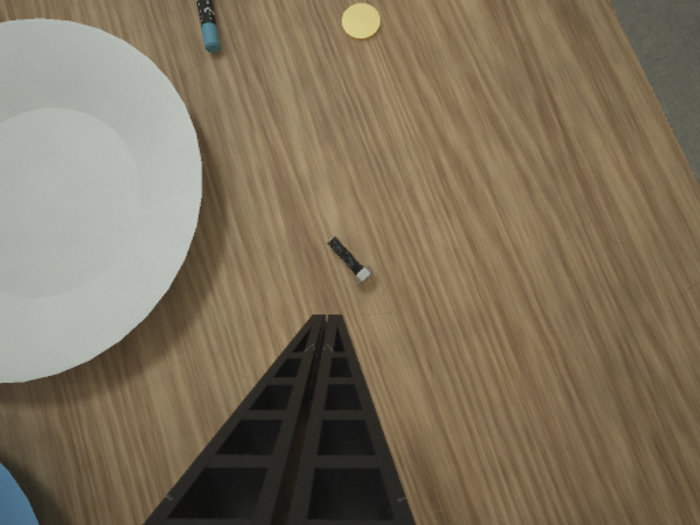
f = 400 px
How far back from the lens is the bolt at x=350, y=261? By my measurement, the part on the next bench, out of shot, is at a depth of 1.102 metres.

0.19 metres.

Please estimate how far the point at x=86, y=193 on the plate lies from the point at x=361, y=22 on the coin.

0.168 metres.

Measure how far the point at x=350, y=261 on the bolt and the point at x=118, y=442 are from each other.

0.141 metres.

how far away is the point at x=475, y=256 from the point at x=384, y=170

0.063 metres.

